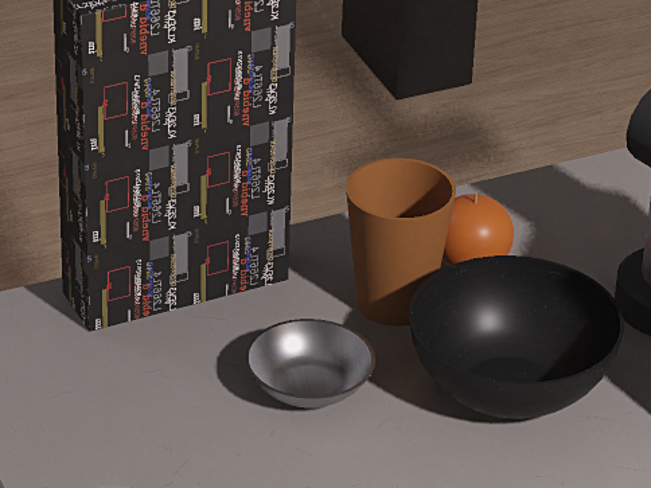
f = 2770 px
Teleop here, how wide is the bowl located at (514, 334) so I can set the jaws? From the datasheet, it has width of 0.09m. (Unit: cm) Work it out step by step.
True size ≈ 9.0 cm (from the question)
Answer: 9.0 cm
